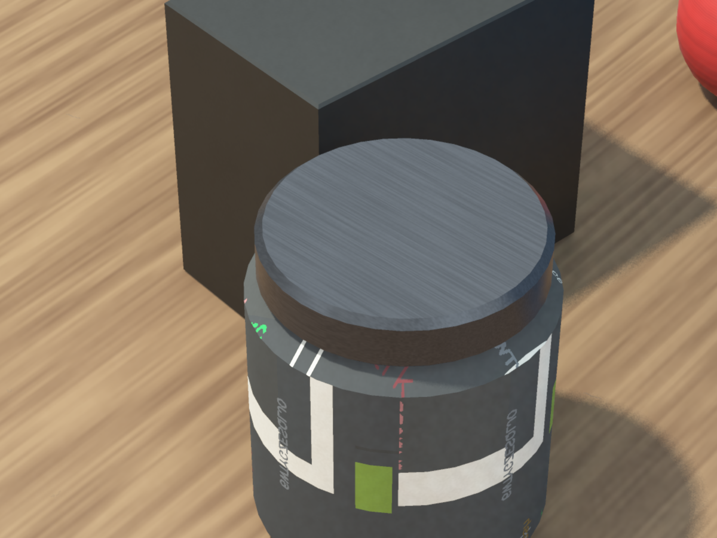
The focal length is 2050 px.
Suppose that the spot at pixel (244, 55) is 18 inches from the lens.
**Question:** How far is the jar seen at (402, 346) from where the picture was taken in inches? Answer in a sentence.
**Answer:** That's 15.6 inches.

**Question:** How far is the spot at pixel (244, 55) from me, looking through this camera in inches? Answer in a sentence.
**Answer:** The stated value is 18 inches.

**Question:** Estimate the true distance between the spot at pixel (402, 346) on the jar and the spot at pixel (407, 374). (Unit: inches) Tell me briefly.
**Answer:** Straight line: 0.3 inches.

